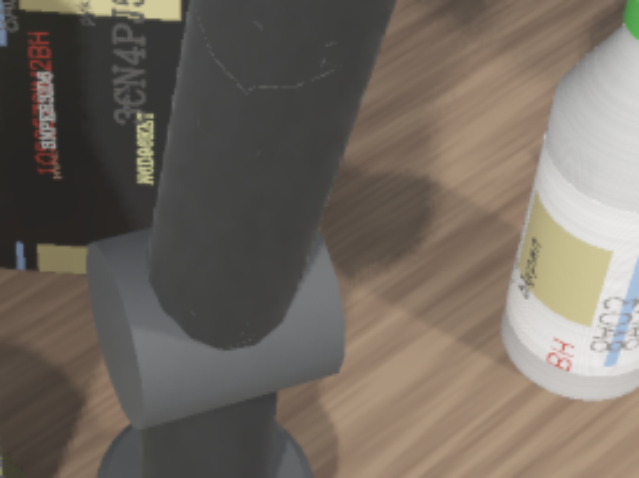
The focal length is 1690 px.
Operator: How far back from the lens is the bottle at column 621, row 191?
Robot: 55.7 cm
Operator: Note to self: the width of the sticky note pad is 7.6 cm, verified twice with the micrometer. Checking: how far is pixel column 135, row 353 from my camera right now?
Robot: 46 cm
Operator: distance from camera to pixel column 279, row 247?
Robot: 41.8 cm
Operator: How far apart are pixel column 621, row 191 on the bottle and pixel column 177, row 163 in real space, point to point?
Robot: 20.3 cm
